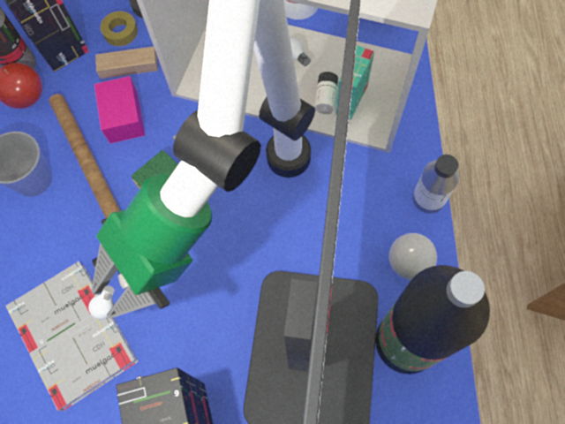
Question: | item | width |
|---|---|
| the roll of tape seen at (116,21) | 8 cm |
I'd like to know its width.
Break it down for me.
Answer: Actual size ≈ 8.0 cm (from the question)
So the width is 8.0 cm.
